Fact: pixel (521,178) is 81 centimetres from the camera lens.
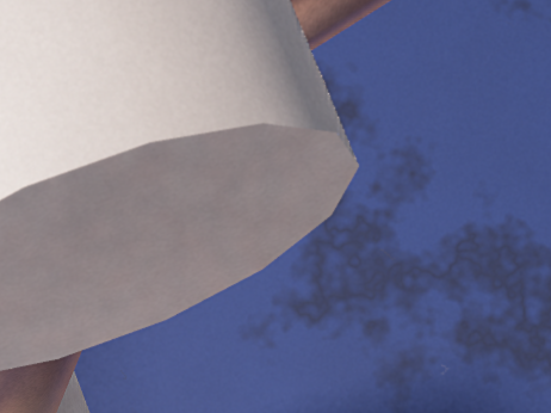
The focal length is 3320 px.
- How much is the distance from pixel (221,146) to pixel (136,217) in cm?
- Roughly 1.9 centimetres.
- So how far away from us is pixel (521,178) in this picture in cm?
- 81 centimetres.
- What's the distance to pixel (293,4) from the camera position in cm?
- Roughly 45.1 centimetres.
